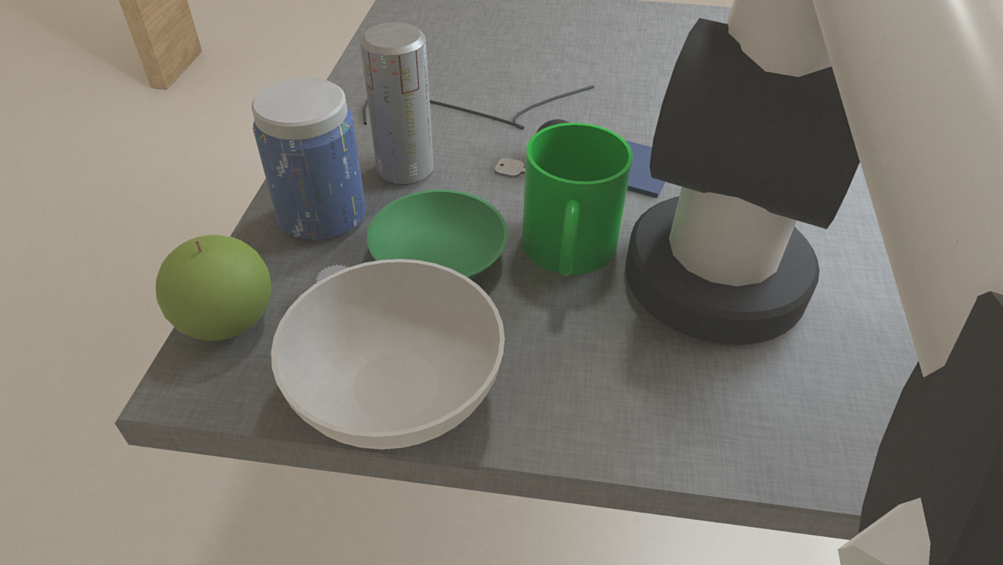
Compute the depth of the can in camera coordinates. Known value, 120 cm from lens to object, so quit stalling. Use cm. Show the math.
Distance ≈ 120.0 cm (your figure)
So the depth is 120.0 cm.
